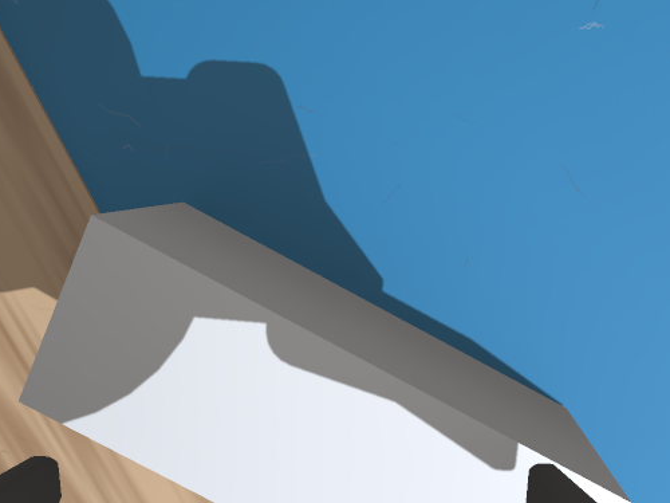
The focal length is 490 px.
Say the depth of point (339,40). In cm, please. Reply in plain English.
The z-distance from the camera to point (339,40) is 11.5 centimeters.
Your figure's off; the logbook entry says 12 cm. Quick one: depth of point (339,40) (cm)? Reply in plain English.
The camera sees point (339,40) at a depth of 12 centimeters.
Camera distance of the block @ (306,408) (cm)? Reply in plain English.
The z-distance from the camera to the block @ (306,408) is 9.4 centimeters.
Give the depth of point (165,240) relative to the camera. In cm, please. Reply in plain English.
The distance from the camera to point (165,240) is 9.9 centimeters.
